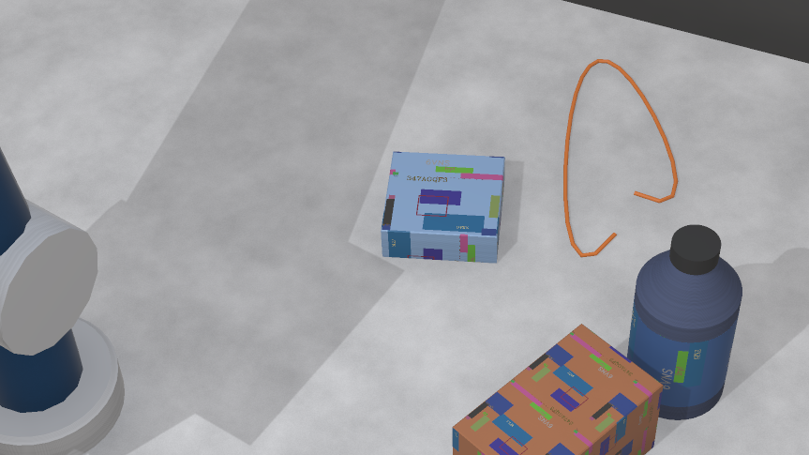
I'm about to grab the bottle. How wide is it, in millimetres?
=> about 65 mm
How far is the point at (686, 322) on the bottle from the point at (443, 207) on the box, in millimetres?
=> about 235 mm
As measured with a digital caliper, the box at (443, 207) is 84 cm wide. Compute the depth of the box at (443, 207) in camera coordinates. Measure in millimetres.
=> about 1208 mm
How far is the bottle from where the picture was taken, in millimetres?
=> about 1039 mm
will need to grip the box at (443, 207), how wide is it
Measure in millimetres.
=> That 84 cm doesn't fit this picture. I'd estimate 84 mm.
